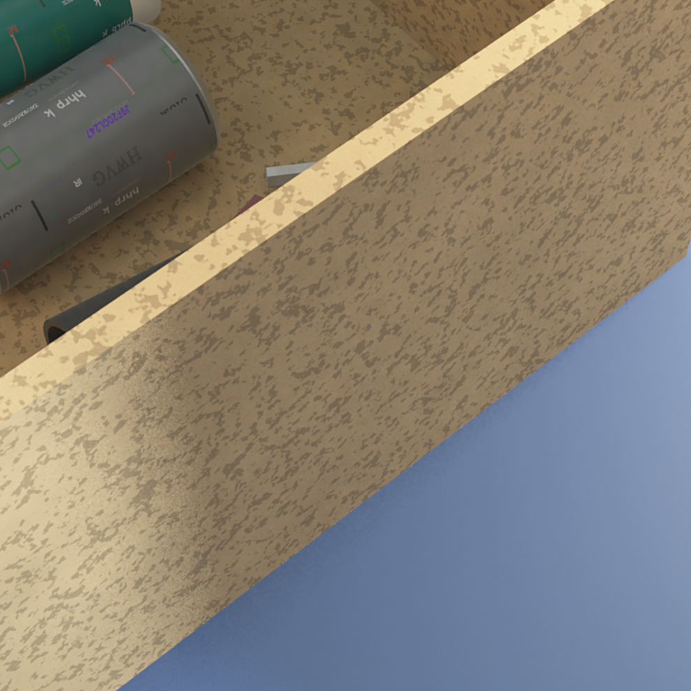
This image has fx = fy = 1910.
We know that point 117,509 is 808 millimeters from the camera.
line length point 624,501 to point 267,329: 287 millimeters
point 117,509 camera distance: 808 millimeters
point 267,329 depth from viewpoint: 787 millimeters
